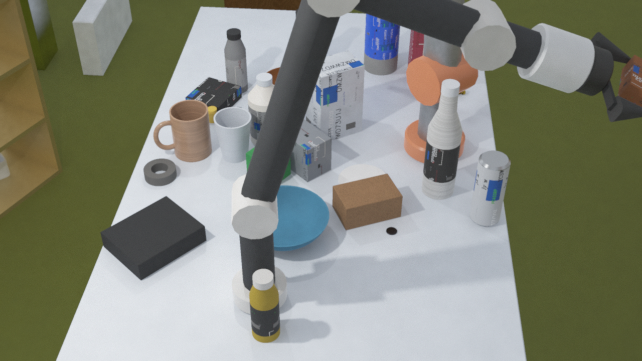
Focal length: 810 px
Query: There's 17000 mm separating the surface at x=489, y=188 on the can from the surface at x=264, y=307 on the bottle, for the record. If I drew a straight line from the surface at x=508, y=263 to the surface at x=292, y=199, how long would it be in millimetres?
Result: 390 mm
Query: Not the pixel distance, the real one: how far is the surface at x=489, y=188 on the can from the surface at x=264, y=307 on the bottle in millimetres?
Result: 17000 mm can't be right. It looks like about 448 mm.
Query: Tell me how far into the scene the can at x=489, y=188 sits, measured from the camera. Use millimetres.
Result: 1368 mm
